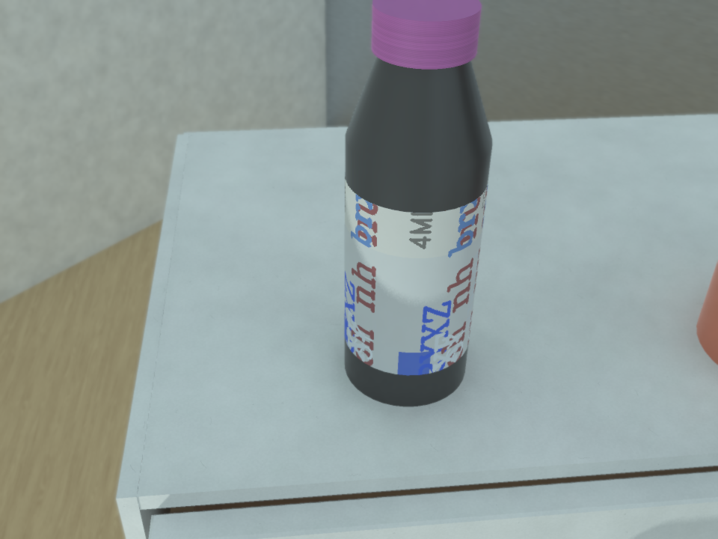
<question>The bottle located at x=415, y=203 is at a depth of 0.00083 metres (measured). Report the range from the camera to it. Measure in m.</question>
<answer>Roughly 0.234 metres. The 0.00083 metres figure must have the wrong number or unit.</answer>
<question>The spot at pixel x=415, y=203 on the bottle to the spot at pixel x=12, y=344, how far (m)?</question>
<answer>About 2.713 metres.</answer>
